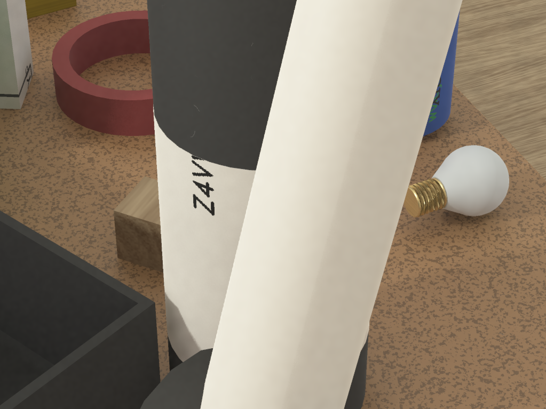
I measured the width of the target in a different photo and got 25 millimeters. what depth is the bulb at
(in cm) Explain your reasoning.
Actual size ≈ 3.2 cm
Opposite edges: (455, 150), (456, 212)
Apparent size = √((456 - 455)² + (212 - 150)²) = 62 px
Focal length ≈ 1440 px
Distance from the camera = focal length · actual size / apparent size = 1440 · 3.2 / 62 = 74.3 cm
